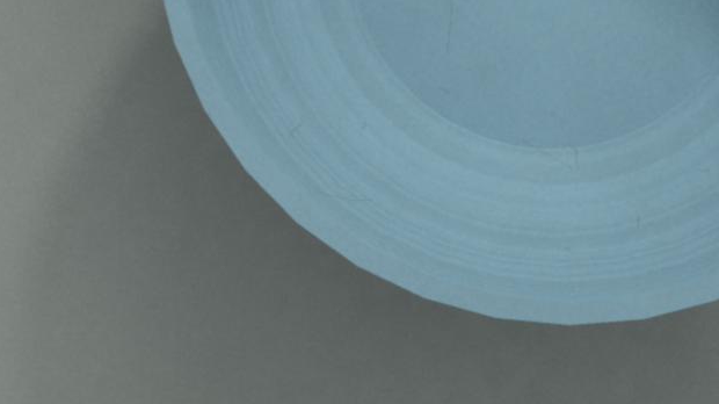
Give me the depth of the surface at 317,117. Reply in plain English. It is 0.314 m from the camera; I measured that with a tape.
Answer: The distance from the camera to the surface at 317,117 is 0.314 m.
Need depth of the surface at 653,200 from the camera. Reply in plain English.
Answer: The camera sees the surface at 653,200 at a depth of 0.316 m.
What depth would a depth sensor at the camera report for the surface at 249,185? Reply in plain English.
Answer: The surface at 249,185 sits 0.328 m from the camera.
